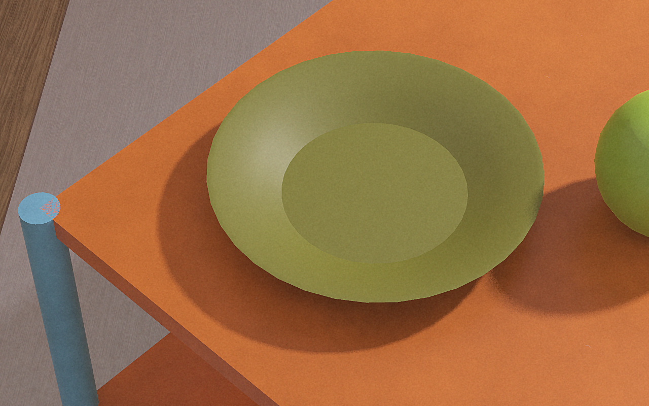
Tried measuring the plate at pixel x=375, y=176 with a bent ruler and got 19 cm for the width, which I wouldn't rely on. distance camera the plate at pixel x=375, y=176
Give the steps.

Real size ≈ 15.6 cm
Edges: (207, 176), (544, 176)
Apparent size = 544 - 207 = 337 px
Focal length ≈ 1620 px
Distance from the camera = focal length * real size / apparent size = 1620 * 15.6 / 337 = 75.0 cm
